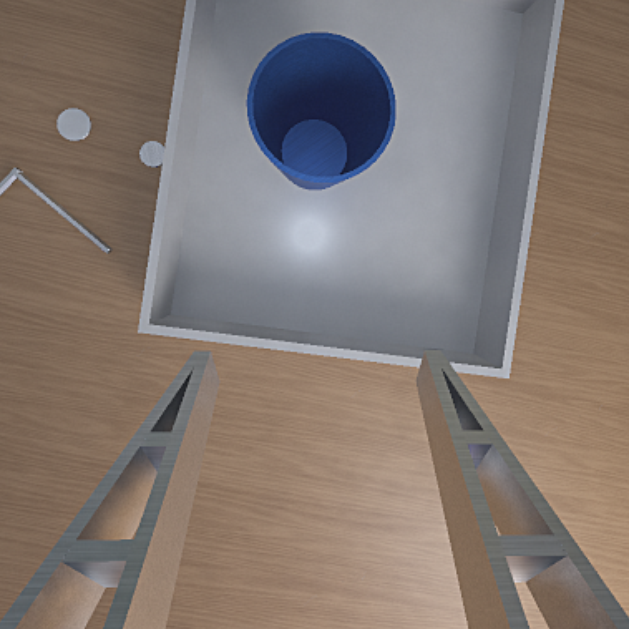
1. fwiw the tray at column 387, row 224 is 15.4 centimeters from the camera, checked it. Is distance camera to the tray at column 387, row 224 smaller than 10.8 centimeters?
No.
